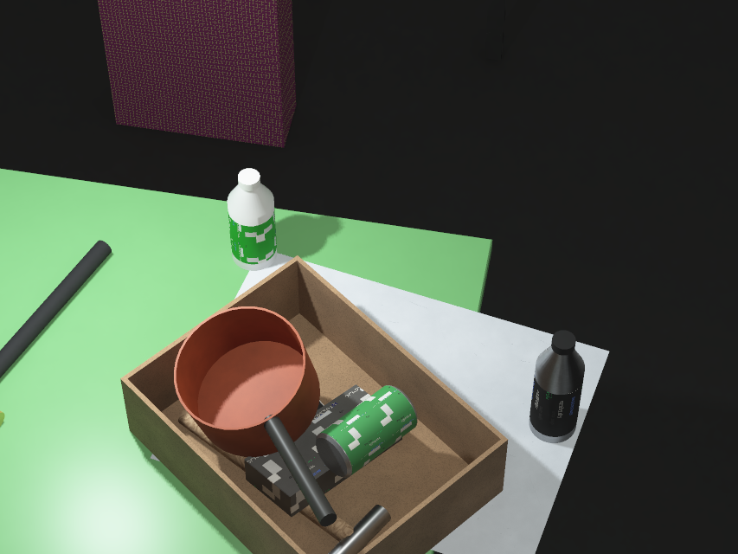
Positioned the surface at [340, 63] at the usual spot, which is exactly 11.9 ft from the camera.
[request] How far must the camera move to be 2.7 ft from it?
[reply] That would be 9.2 ft.
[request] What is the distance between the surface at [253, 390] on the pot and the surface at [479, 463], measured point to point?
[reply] The direct distance between the surface at [253, 390] on the pot and the surface at [479, 463] works out to 0.9 ft.
